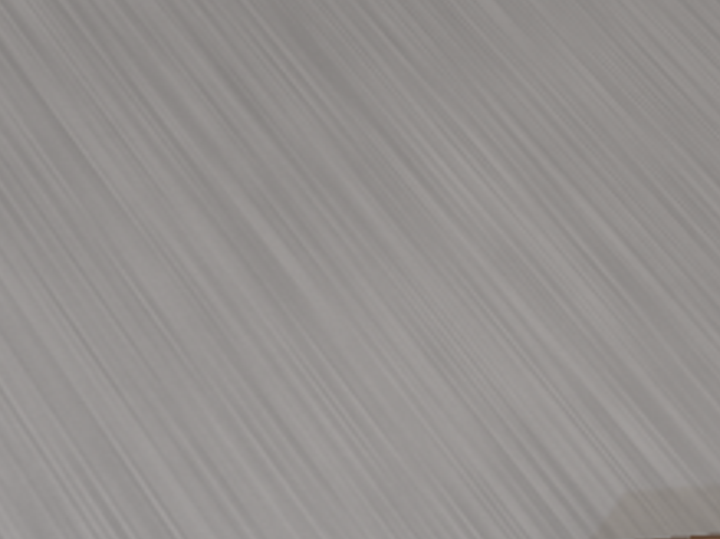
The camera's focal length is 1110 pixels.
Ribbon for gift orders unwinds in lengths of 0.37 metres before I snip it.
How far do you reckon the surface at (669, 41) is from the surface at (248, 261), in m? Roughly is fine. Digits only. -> 0.1
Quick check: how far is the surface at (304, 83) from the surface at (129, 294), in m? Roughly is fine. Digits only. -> 0.05
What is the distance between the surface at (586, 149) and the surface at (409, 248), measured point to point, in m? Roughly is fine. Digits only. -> 0.04
